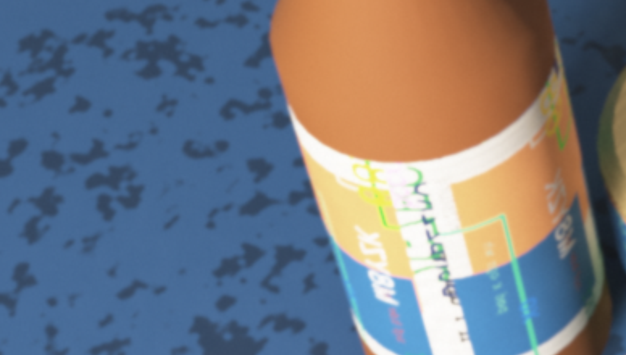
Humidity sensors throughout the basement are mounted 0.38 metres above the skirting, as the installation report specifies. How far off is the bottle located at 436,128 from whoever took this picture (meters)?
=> 0.586 metres
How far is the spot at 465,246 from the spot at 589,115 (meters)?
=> 0.109 metres
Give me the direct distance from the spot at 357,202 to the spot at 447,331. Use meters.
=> 0.041 metres
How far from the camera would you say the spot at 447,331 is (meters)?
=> 0.631 metres
